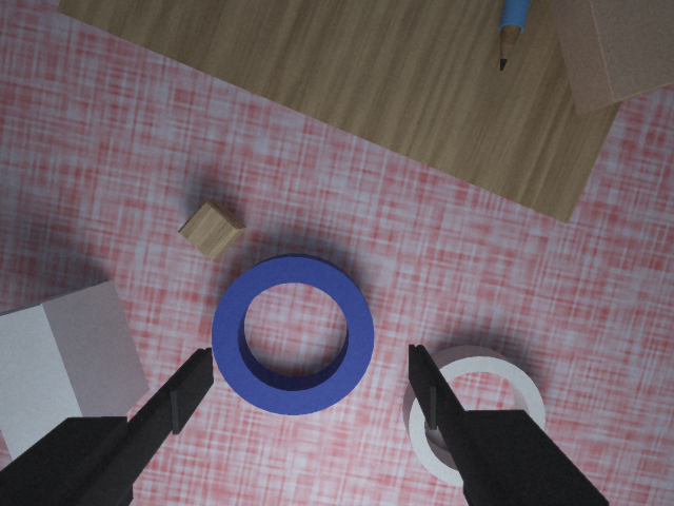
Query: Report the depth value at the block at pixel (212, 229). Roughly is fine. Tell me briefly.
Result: Its depth is about 11 inches.
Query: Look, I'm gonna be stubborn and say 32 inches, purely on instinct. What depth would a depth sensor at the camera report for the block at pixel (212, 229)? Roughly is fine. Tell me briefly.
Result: Its depth is about 11 inches.
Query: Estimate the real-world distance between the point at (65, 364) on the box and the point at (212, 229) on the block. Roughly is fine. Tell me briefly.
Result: Roughly 4 inches.
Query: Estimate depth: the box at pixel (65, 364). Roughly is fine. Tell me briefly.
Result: Maybe 9 inches.
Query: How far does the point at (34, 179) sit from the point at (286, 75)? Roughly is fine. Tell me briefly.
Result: Roughly 8 inches.
